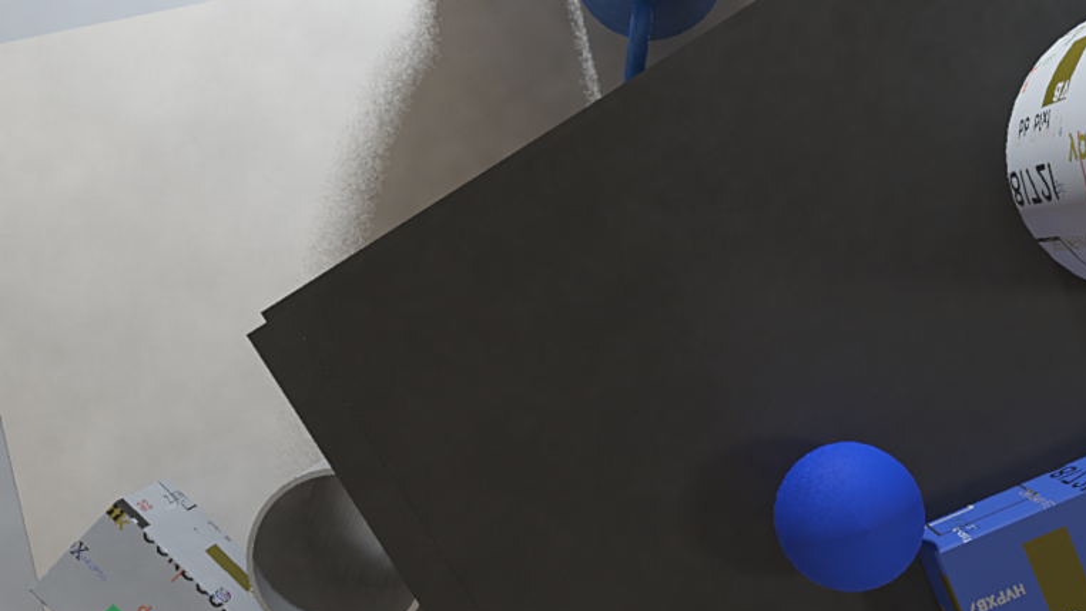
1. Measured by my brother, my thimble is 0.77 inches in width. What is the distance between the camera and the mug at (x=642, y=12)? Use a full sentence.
The distance between the lens and the mug at (x=642, y=12) is 22 inches.
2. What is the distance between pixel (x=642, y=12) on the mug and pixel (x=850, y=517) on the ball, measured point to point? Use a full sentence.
As the crow flies, pixel (x=642, y=12) on the mug to pixel (x=850, y=517) on the ball is 12 inches.
